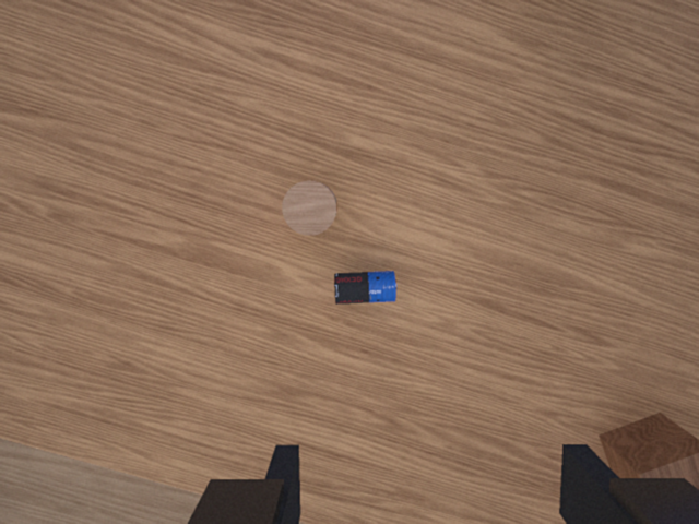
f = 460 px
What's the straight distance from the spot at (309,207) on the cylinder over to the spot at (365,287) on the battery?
3.2 in
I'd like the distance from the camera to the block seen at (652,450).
14.8 in
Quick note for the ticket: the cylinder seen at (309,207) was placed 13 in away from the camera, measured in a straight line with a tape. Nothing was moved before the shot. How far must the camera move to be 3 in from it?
10 in
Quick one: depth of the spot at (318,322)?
15.4 in
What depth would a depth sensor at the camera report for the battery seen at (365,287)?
14.2 in
